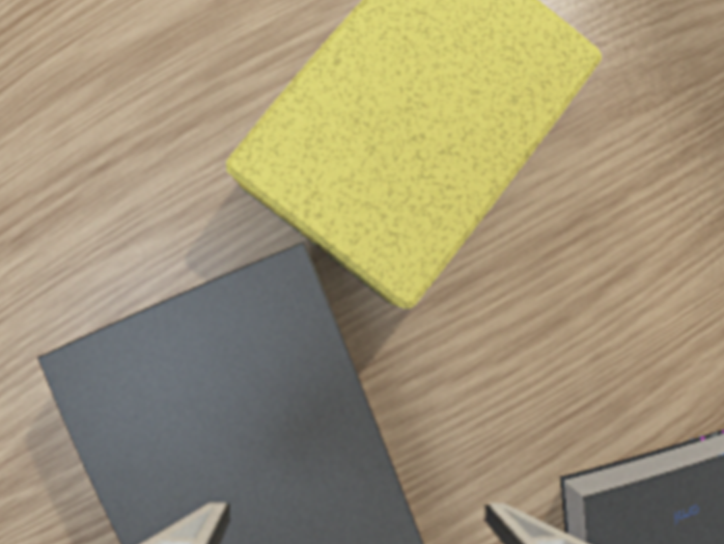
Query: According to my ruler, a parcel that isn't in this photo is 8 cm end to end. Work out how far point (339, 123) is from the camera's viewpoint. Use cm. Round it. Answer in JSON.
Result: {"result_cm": 19}
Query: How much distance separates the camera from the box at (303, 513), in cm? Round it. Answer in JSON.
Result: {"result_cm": 18}
